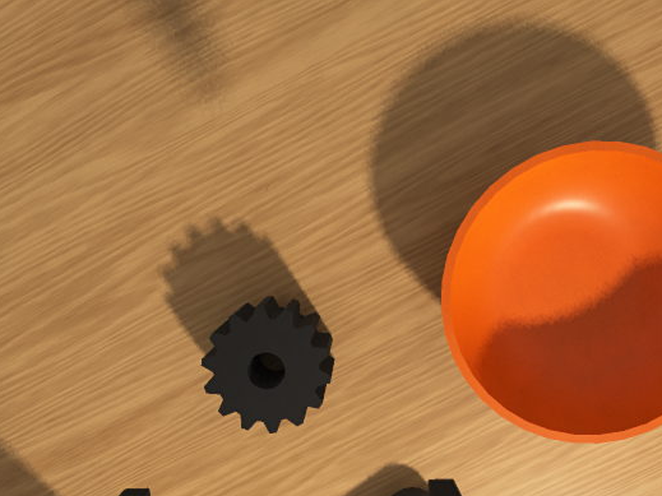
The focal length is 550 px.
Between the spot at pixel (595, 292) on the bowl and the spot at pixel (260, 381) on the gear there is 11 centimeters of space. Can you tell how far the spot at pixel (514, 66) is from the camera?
17.1 centimeters

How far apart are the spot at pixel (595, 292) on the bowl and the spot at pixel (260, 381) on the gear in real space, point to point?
11 centimeters

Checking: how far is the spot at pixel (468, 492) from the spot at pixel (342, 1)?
16.7 centimeters

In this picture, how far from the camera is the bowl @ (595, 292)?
17.2 centimeters

